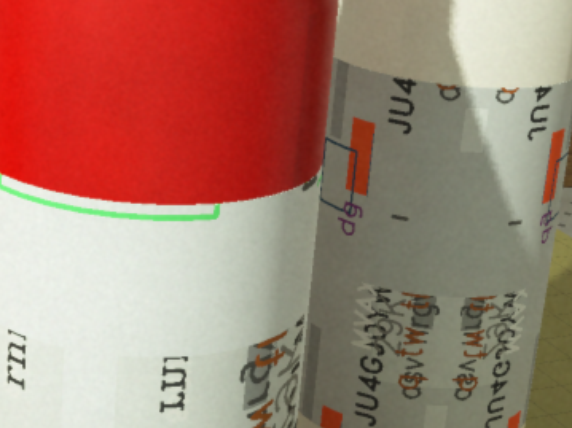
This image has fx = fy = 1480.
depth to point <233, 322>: 0.3 m.
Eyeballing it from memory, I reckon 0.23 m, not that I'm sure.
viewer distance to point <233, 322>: 0.3 m.
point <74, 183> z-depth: 0.28 m.
